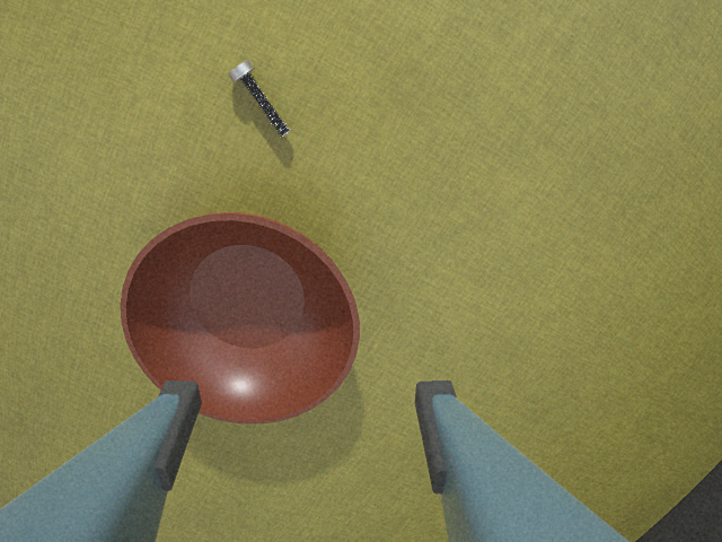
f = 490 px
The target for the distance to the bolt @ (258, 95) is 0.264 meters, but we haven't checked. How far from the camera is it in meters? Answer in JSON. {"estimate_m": 0.201}
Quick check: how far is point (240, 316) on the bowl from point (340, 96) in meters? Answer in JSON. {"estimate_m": 0.121}
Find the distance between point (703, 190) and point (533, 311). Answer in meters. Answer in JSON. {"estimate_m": 0.127}
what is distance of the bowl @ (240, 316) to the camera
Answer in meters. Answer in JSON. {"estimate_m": 0.25}
